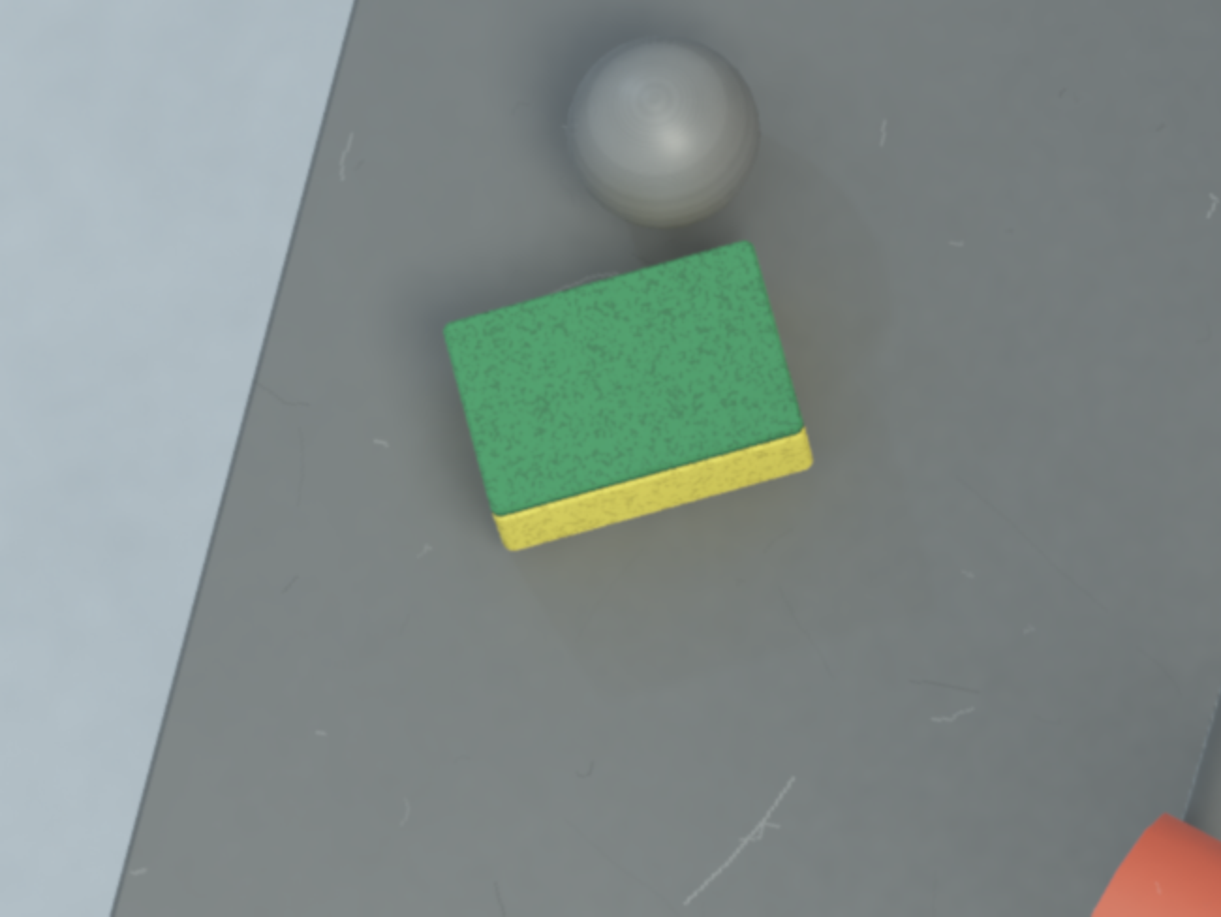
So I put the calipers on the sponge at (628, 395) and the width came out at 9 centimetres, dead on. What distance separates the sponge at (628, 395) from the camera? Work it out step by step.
Actual span = 9.0 cm (given)
Edges: (471, 439), (782, 352)
Span in the image = √((782 − 471)² + (439 − 352)²) = 323 px
Focal length ≈ 10860 px
Depth = focal length × actual span / span in the image = 10860 × 9.0 / 323 = 302.6 cm
